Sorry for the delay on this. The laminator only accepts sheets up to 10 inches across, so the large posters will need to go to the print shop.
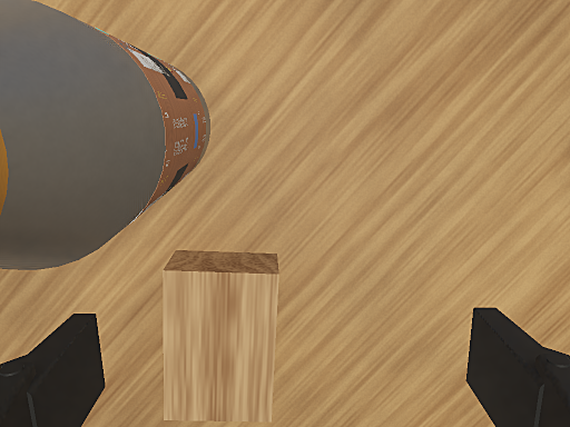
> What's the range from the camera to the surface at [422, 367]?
8.1 inches
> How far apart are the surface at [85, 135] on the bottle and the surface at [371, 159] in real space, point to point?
5.2 inches
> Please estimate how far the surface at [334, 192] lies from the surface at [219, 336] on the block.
2.8 inches
